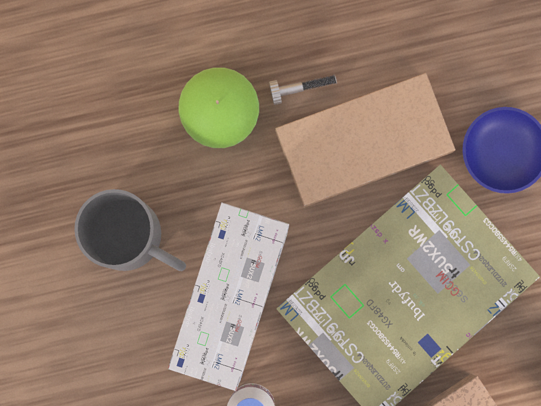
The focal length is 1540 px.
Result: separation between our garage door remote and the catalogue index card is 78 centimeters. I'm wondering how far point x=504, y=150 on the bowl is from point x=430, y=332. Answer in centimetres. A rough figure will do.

20 centimeters

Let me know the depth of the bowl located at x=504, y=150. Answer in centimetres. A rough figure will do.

155 centimeters

